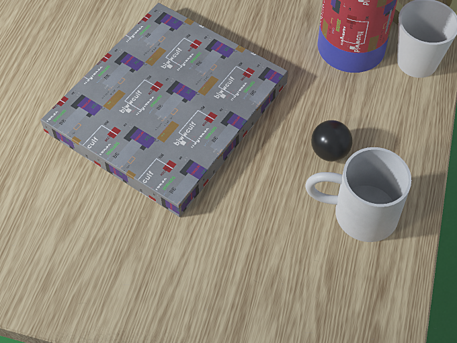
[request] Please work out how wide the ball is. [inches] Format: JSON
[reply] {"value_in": 1.8}
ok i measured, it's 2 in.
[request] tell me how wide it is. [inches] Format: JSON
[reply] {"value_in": 2}
